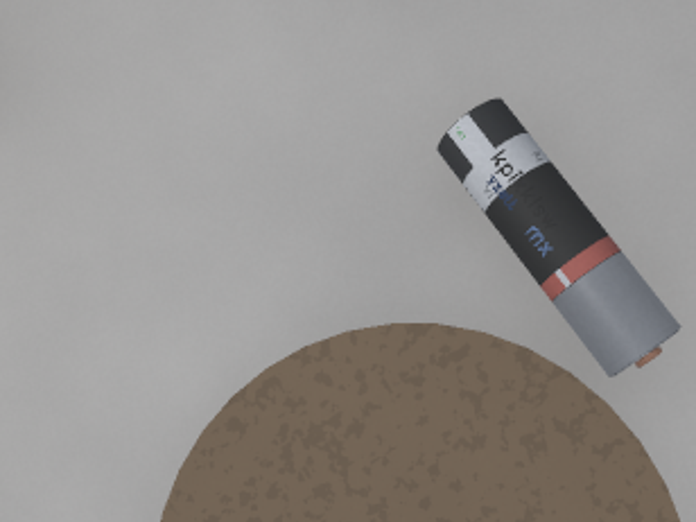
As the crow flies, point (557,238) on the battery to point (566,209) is 0.5 centimeters.
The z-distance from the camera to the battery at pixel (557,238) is 14.7 centimeters.
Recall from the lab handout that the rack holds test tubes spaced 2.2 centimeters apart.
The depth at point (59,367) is 17.3 centimeters.
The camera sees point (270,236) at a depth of 17 centimeters.
